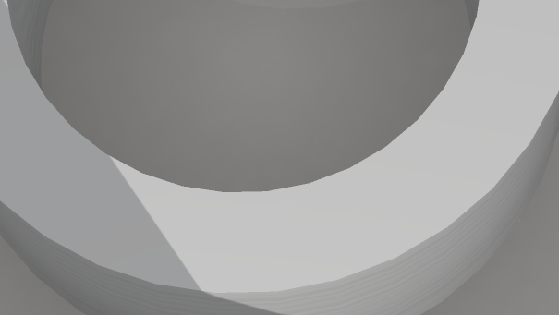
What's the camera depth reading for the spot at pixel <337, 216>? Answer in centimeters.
43.4
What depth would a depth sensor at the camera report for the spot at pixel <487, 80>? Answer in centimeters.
44
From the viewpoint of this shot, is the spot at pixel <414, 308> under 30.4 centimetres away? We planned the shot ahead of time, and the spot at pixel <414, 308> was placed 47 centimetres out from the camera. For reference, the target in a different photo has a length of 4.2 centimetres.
no
